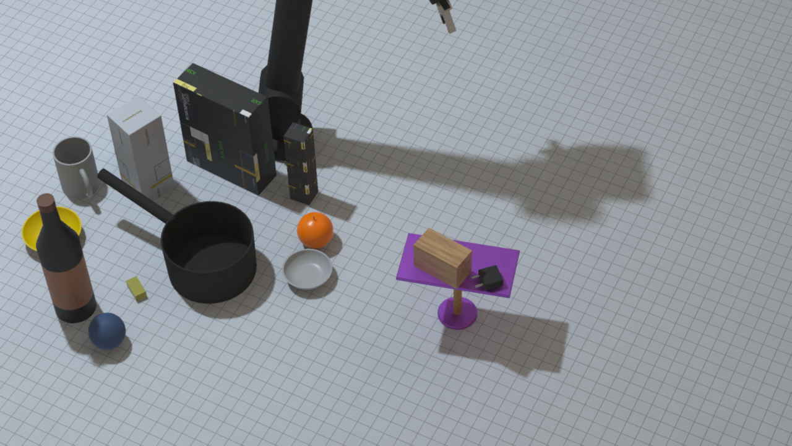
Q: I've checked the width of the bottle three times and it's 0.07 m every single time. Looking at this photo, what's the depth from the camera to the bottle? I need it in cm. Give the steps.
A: Real size: about 7.0 cm (as stated)
Opposite edges: (40, 264), (82, 251)
Size in pixels = sqrt((82 - 40)^2 + (264 - 251)^2) = 44 px
Focal length: about 1620 px
Depth = focal length * real size / size in pixels = 1620 * 7.0 / 44 = 257.7 cm
